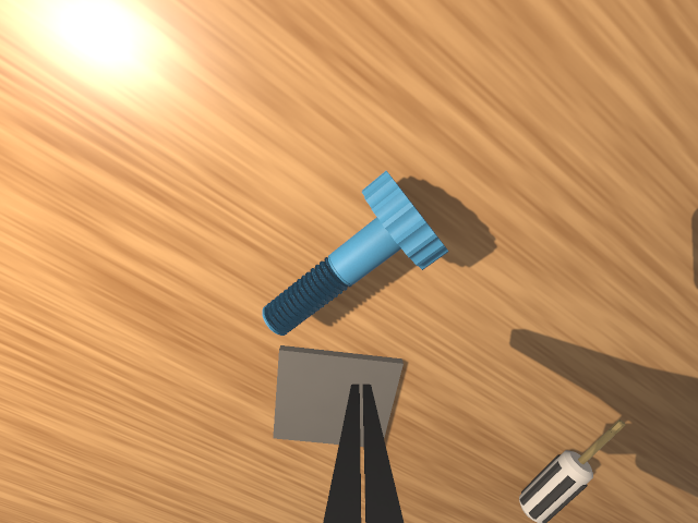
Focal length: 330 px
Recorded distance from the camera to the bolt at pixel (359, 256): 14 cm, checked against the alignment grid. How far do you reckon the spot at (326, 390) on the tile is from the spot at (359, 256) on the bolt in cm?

10.4 cm.

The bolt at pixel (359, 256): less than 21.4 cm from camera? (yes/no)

Yes.

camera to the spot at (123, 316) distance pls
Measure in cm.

18.7 cm.

